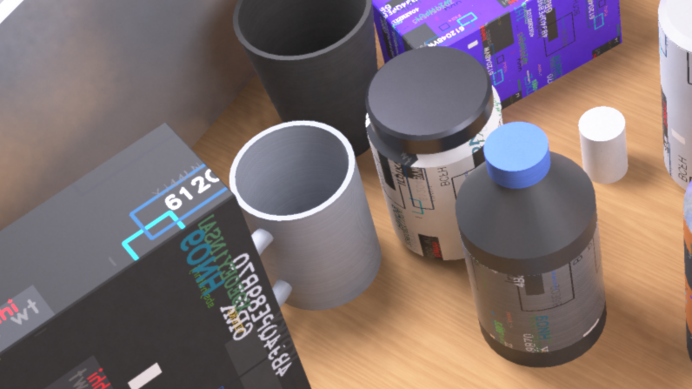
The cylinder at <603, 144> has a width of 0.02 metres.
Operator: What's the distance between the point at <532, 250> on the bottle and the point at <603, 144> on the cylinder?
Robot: 0.114 metres
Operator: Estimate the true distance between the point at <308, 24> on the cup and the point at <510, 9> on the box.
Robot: 0.101 metres
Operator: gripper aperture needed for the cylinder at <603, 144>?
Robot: 0.02 metres
